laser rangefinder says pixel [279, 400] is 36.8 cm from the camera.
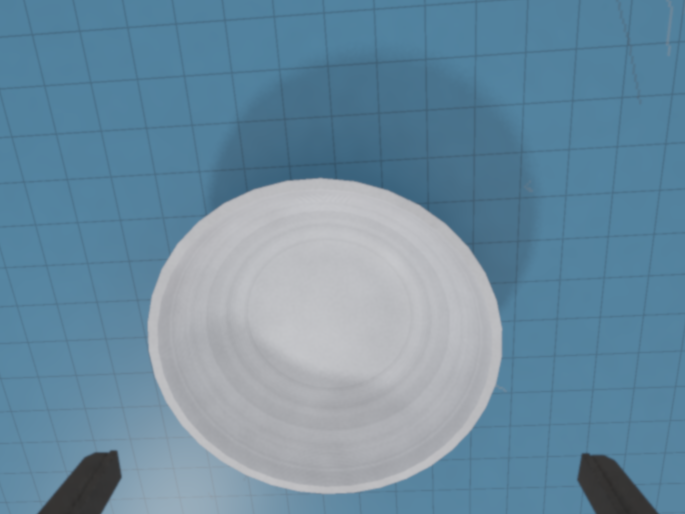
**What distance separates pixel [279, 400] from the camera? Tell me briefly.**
Depth: 36.8 cm.

